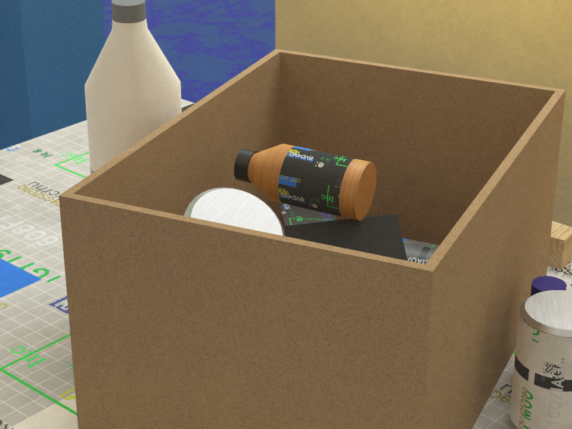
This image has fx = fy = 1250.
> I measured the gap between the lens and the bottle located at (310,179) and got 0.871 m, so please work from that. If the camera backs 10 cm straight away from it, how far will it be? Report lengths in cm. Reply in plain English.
That comes to 97.1 cm.
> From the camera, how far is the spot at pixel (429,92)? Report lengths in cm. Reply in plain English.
97.1 cm from the camera.
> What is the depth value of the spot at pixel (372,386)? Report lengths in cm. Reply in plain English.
71.7 cm from the camera.
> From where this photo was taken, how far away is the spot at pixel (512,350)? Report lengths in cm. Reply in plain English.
92 cm.
